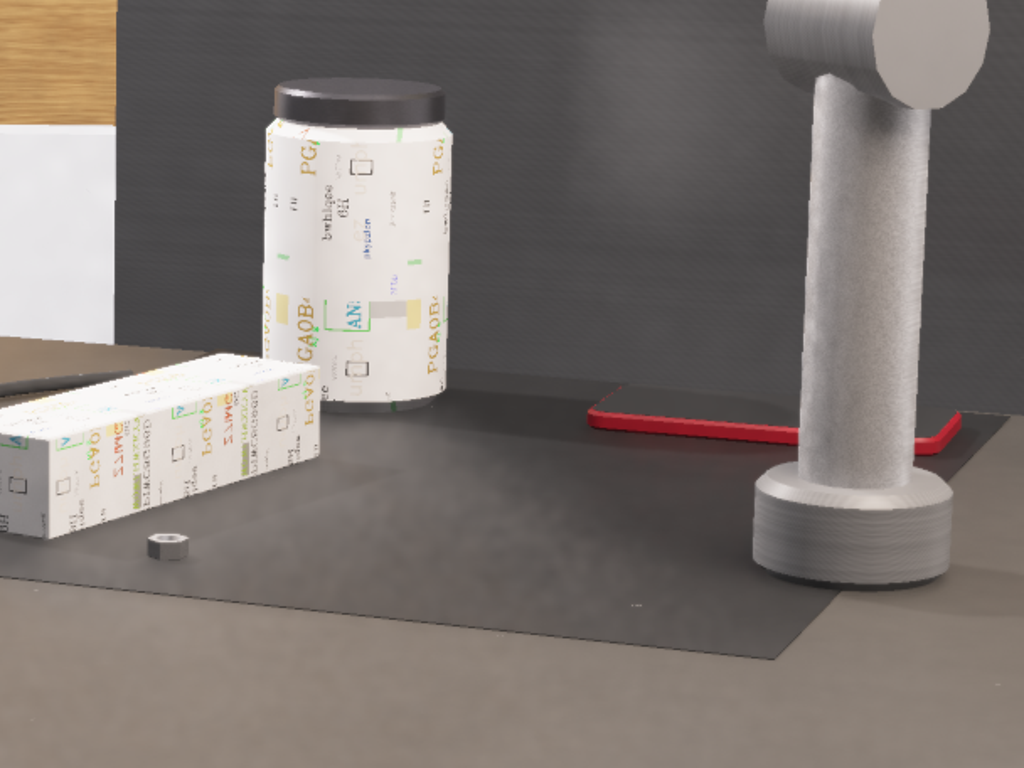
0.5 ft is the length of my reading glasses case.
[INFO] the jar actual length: 0.5 ft
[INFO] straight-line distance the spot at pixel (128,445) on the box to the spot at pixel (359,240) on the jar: 0.8 ft
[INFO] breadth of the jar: 0.3 ft
